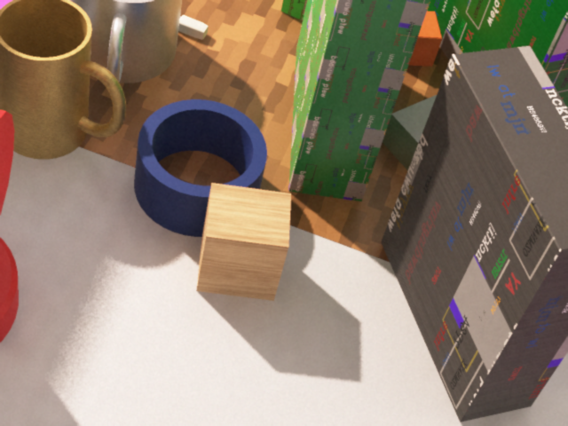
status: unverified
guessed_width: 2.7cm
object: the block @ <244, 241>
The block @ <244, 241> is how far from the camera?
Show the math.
Physical span ≈ 5.9 cm
Opposite edges: (202, 236), (288, 247)
Apparent span = √((288 − 202)² + (247 − 236)²) = 87 px
Focal length ≈ 1140 px
Depth = focal length × physical span ÷ apparent span = 1140 × 5.9 ÷ 87 = 77.3 cm
